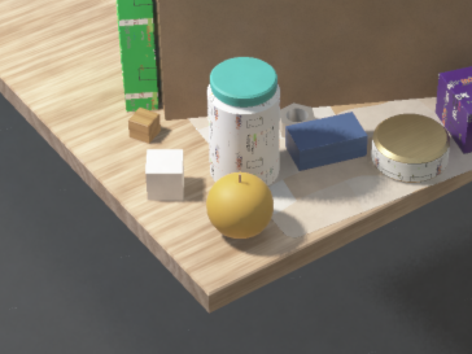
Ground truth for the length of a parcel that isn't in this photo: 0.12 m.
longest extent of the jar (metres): 0.12
